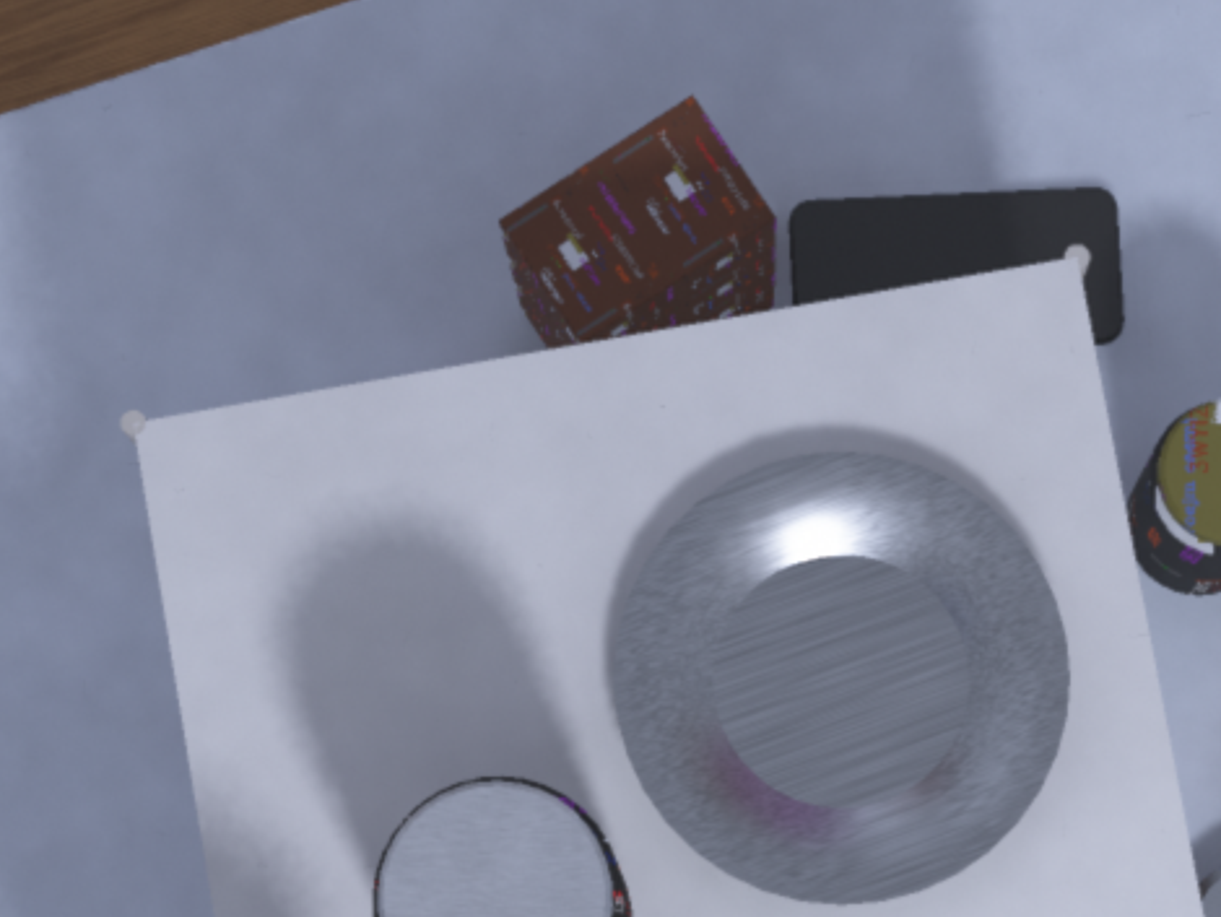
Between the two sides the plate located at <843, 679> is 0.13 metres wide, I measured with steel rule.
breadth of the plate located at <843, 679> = 0.13 metres
